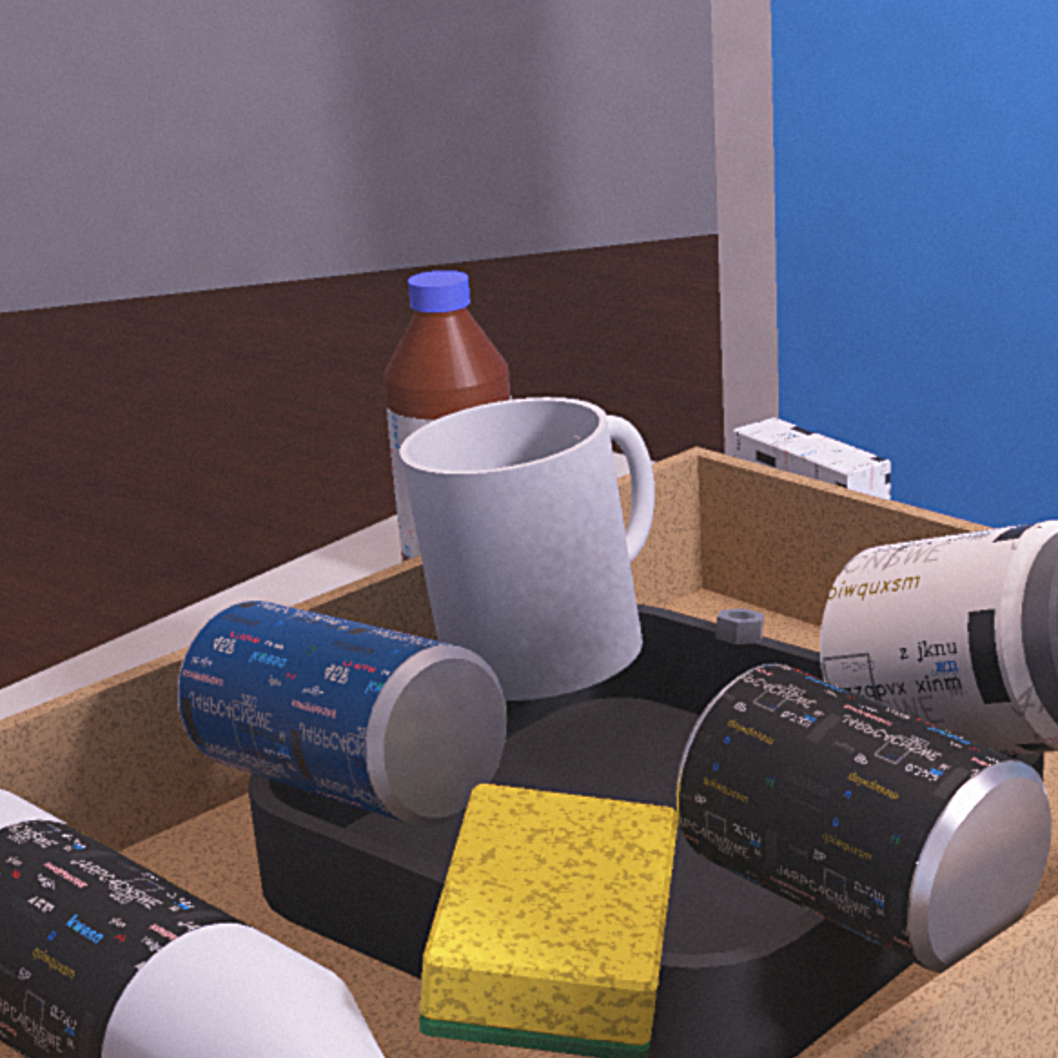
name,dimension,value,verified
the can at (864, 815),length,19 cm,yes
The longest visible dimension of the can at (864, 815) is 19 cm.
